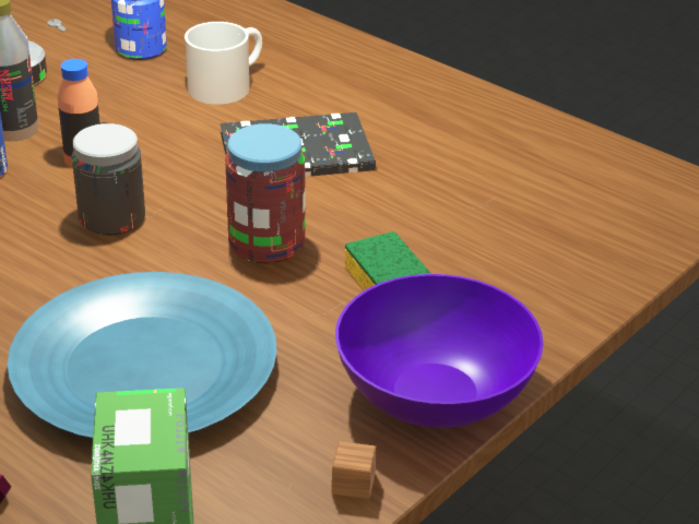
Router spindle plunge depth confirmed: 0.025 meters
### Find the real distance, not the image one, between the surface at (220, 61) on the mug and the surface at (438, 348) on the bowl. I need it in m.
0.57 meters

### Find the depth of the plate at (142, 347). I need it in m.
1.47 meters

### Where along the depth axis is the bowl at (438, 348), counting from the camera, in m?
1.47 meters

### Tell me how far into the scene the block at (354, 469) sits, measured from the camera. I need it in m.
1.29 meters

